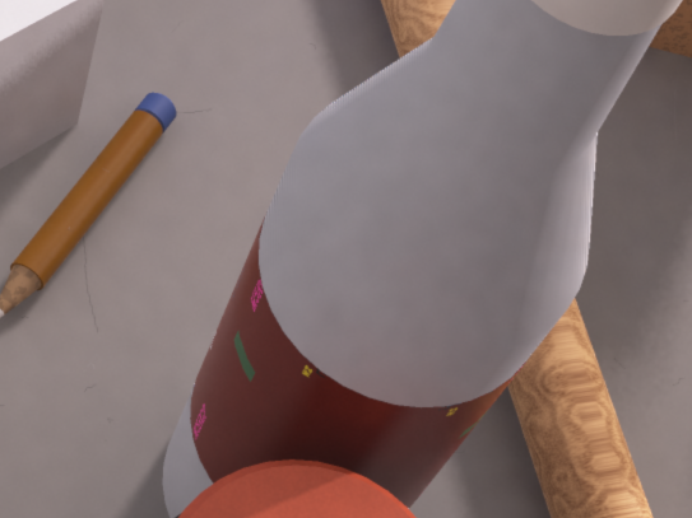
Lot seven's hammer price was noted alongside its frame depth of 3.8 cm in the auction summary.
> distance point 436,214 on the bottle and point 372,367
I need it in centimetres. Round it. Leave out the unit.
4
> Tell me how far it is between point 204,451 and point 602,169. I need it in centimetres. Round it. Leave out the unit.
18
